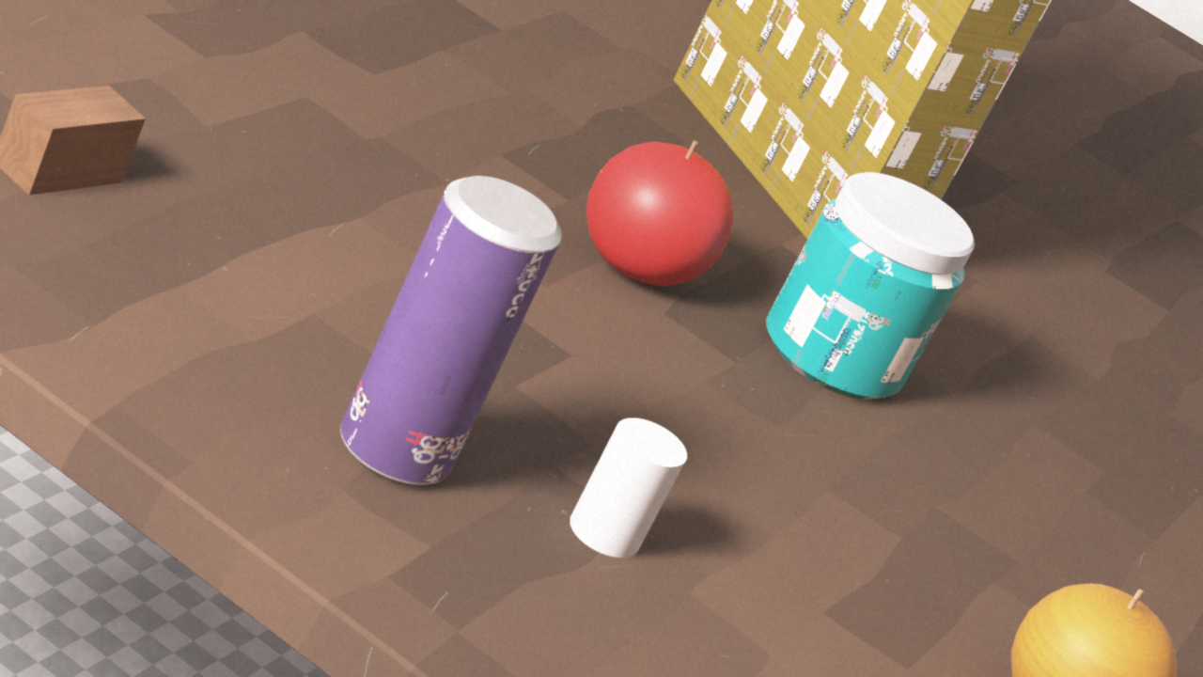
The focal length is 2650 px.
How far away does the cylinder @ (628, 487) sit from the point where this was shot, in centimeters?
The depth is 116.4cm.
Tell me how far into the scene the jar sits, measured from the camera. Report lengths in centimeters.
Roughly 136.6cm.
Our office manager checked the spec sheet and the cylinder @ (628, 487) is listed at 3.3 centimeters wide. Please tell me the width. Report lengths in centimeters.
3.3cm
